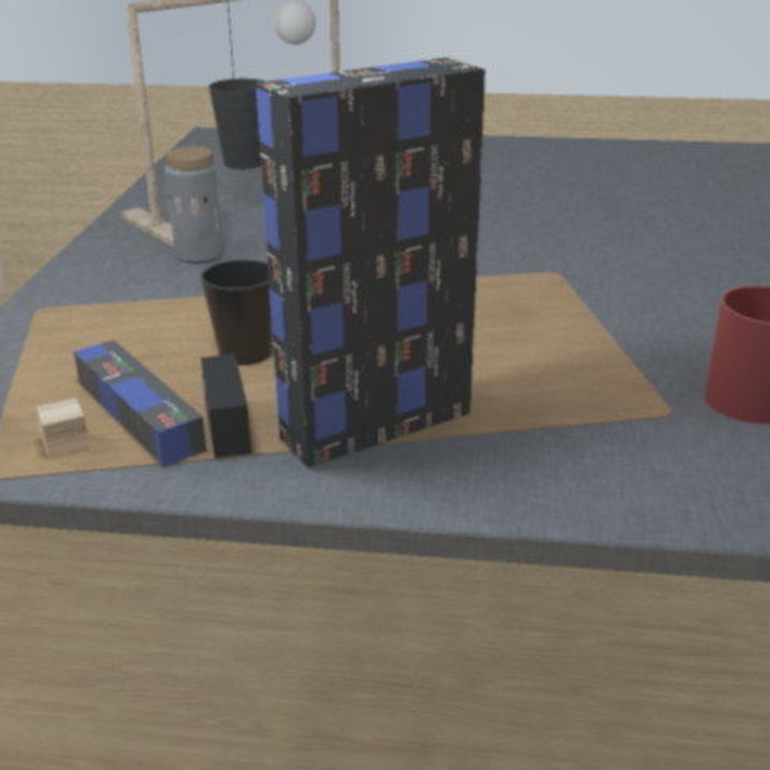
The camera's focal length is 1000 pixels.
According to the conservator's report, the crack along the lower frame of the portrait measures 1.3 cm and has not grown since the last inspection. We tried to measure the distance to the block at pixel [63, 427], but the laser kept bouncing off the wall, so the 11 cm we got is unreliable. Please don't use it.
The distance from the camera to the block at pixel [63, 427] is 89.4 cm.
